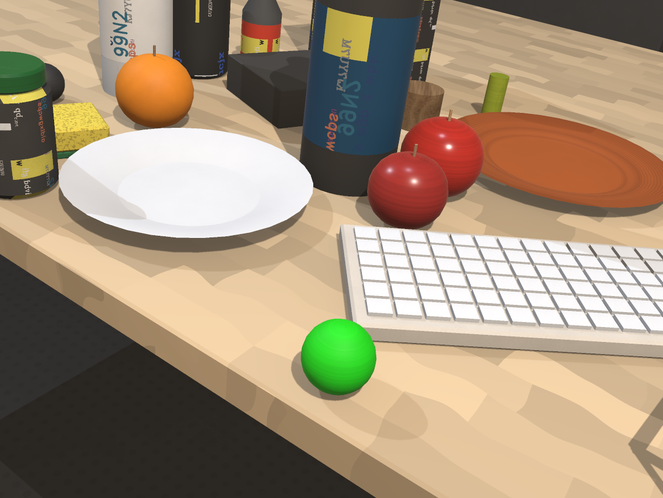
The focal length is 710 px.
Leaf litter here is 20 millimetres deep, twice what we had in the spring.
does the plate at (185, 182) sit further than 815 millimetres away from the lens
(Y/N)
N
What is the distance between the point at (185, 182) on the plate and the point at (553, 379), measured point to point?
~338 millimetres
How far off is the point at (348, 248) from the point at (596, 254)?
~196 millimetres
